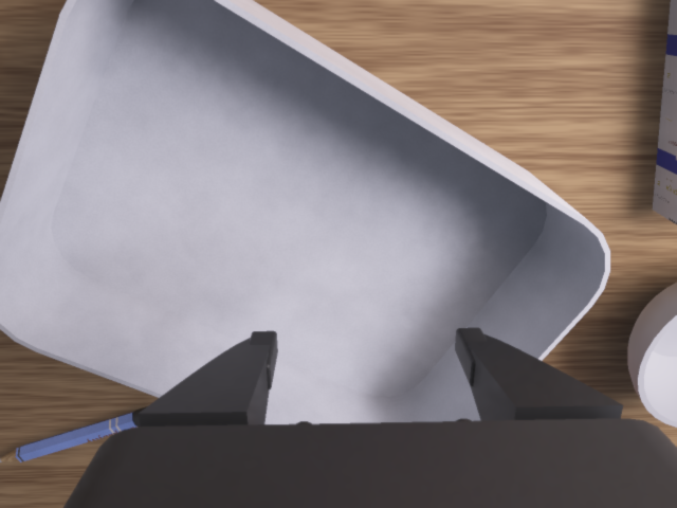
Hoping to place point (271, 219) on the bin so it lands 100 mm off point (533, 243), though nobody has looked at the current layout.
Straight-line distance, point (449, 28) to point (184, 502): 200 mm.
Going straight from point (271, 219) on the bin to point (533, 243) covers 132 mm.
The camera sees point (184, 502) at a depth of 87 mm.
